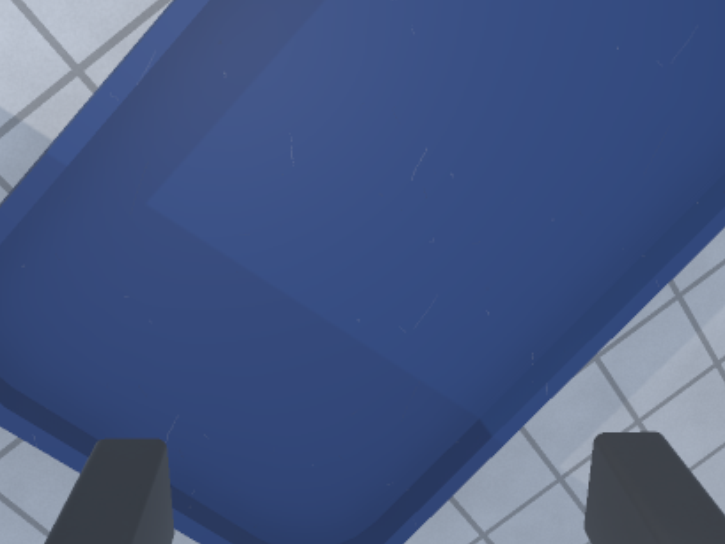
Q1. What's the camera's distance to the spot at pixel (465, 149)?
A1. The depth is 23 cm.

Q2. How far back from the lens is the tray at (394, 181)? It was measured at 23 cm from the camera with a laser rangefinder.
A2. According to the information above, 23 cm.

